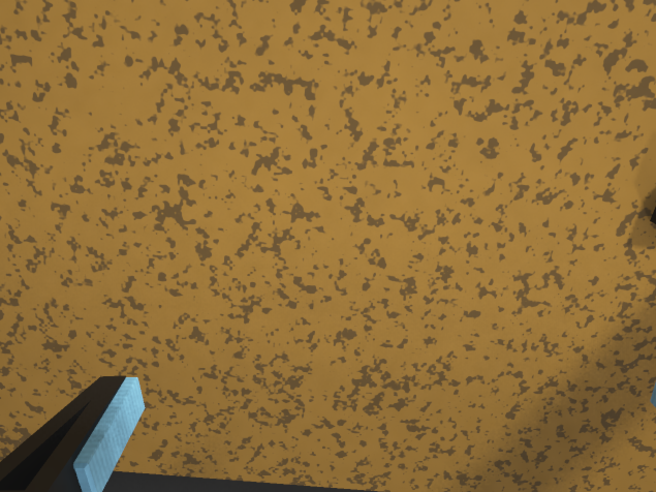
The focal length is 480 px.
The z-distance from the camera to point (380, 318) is 27.1 centimetres.
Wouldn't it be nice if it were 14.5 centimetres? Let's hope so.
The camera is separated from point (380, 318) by 27.1 centimetres.
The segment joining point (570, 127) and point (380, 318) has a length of 13.8 centimetres.
